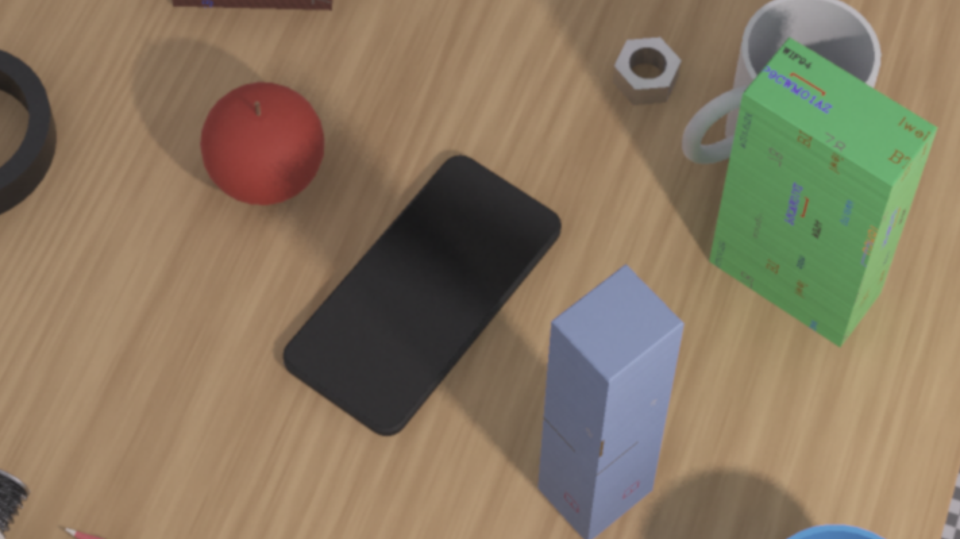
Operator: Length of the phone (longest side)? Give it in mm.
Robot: 153
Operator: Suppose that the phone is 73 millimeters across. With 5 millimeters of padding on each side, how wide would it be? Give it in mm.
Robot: 83
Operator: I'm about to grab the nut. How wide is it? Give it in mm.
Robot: 34
